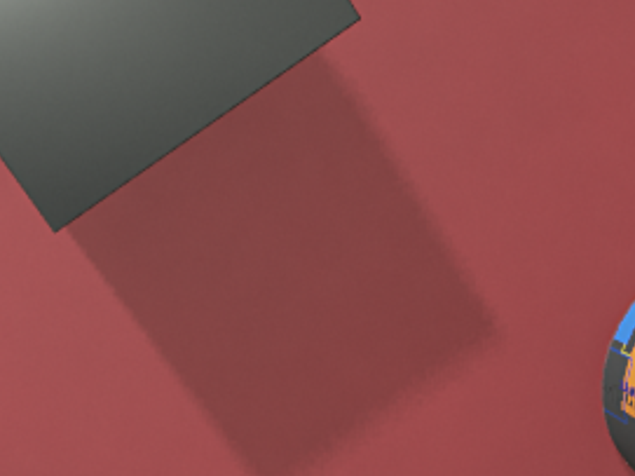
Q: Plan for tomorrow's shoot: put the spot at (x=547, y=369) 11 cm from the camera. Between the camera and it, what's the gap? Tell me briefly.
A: 25.6 cm, roughly.
